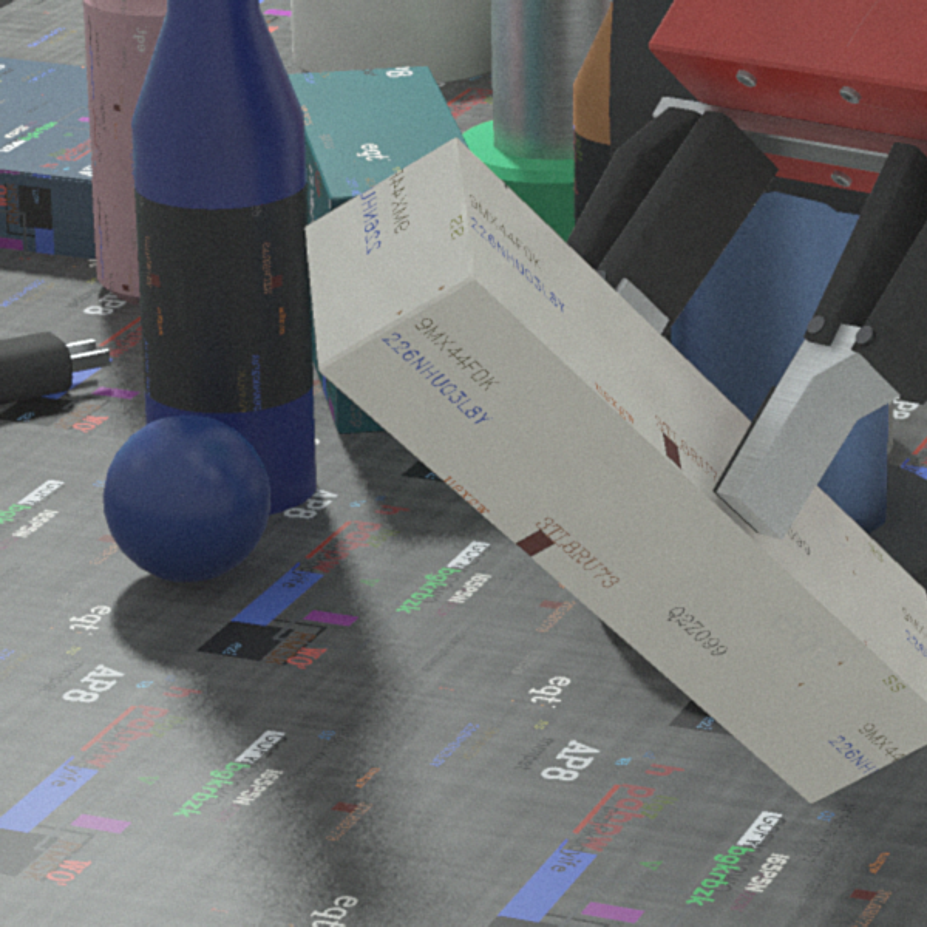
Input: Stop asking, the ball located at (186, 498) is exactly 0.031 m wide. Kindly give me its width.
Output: 0.031 m
